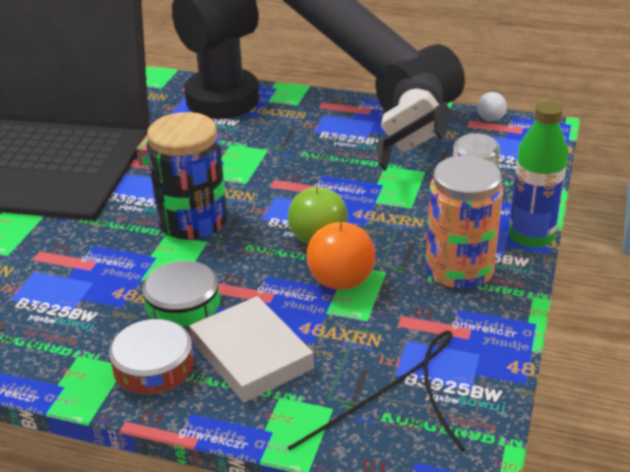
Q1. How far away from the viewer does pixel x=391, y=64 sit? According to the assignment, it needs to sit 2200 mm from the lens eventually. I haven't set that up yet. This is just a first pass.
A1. around 1320 mm

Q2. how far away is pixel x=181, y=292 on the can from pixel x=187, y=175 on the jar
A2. around 154 mm

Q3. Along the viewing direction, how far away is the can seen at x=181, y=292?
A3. around 1056 mm

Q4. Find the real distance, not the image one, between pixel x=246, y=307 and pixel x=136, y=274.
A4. around 168 mm

